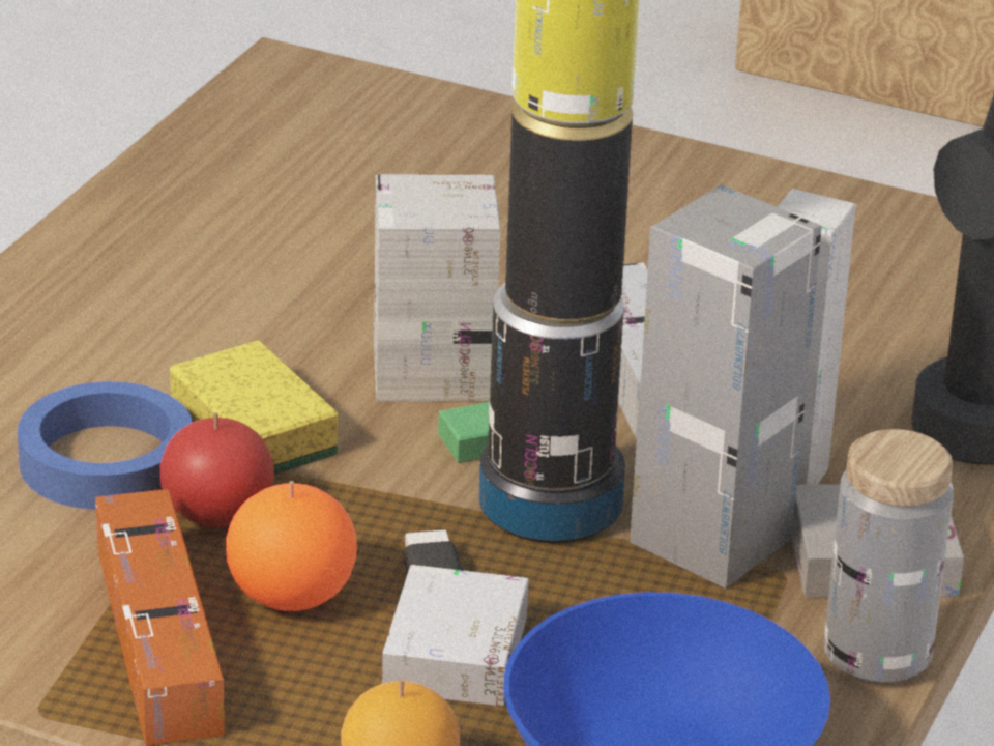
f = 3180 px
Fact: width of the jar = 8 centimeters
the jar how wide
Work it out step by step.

Real span: about 8.0 cm (as stated)
No estimate is needed, so the answer is 8.0 cm.
